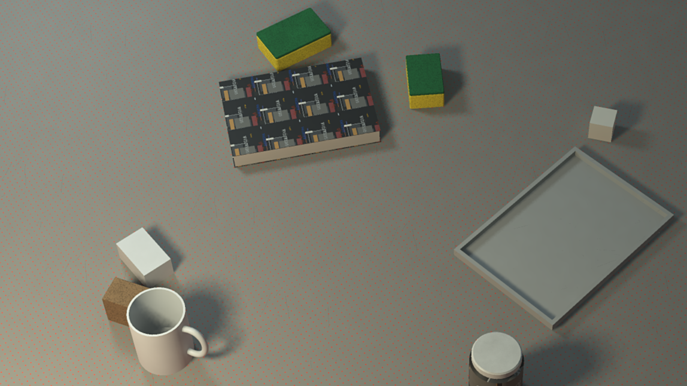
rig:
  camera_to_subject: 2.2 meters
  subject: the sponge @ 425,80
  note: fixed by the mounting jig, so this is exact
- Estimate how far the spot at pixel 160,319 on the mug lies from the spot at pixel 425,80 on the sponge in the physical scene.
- 0.51 meters
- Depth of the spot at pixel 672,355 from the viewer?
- 1.95 meters
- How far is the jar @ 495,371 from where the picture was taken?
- 1.84 meters
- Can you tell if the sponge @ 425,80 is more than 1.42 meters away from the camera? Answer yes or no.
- yes
